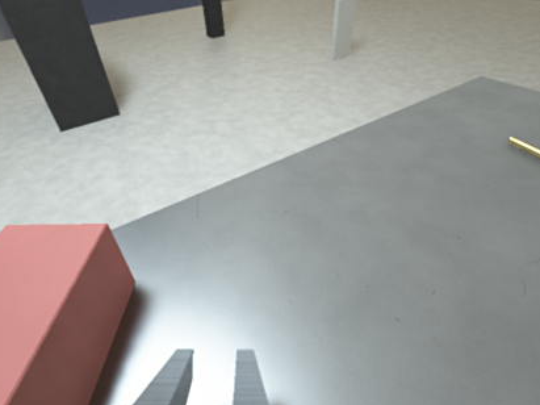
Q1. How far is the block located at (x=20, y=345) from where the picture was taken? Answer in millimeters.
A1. About 98 millimeters.

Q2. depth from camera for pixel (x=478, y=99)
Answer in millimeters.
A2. About 321 millimeters.

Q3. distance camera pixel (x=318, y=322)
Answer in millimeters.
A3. About 148 millimeters.

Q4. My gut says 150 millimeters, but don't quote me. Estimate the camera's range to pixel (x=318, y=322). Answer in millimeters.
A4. About 148 millimeters.

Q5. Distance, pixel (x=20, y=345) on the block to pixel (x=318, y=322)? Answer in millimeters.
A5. About 111 millimeters.

